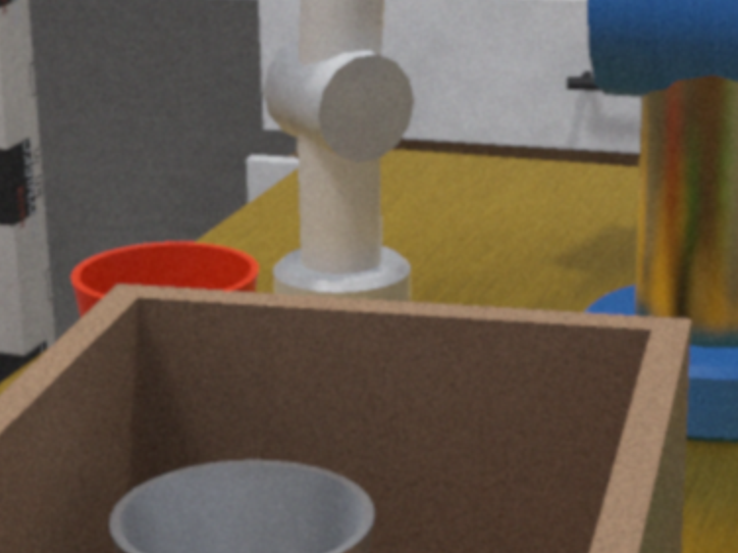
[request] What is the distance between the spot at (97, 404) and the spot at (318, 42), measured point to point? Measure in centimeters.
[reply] 32.6
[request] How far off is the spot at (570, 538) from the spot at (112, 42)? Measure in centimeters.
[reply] 429.8
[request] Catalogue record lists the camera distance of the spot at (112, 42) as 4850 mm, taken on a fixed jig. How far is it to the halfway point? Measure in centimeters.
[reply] 242.5
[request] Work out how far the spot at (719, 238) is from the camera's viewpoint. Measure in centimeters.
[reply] 83.4
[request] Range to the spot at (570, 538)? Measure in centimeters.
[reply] 66.5
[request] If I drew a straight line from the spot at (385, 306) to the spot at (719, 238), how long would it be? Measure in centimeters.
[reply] 22.8
